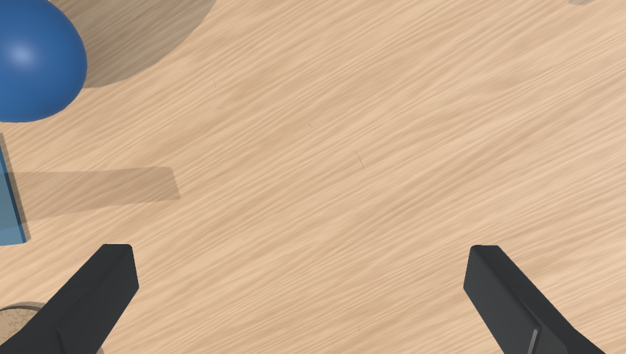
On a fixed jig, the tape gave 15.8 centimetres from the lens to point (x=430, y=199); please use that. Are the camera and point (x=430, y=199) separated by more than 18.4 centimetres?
no
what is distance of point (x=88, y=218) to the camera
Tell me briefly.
The camera is 17 centimetres from point (x=88, y=218).
